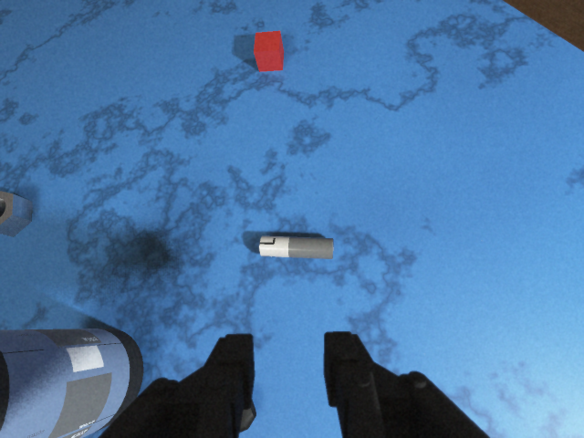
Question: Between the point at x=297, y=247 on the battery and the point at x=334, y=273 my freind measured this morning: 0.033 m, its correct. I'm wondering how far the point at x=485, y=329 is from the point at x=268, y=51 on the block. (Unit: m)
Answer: 0.267 m.

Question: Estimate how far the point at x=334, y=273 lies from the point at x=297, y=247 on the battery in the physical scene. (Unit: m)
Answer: 0.033 m.

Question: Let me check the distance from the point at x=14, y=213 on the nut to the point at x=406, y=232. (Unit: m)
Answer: 0.31 m.

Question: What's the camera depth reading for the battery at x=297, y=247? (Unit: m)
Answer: 0.212 m.

